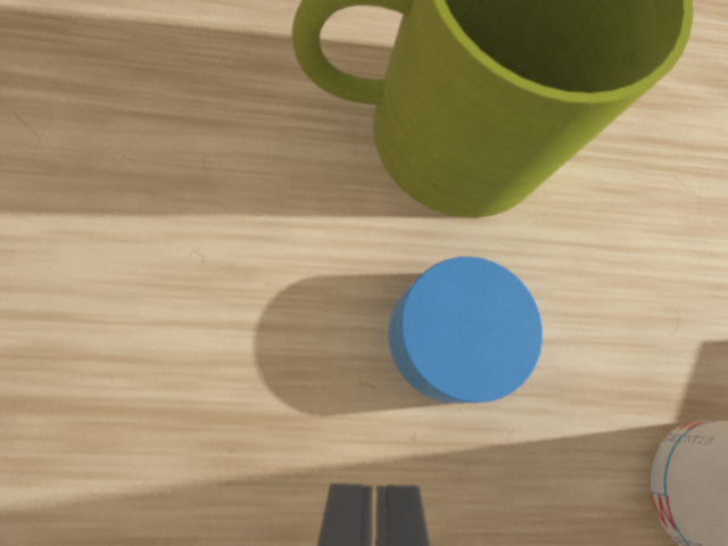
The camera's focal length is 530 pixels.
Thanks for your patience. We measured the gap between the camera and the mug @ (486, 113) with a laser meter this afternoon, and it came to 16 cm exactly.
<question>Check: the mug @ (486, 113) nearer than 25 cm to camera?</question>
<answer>Yes</answer>
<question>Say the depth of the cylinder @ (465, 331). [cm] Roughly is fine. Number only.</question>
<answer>19</answer>
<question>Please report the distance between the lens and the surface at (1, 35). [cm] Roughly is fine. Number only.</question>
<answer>22</answer>
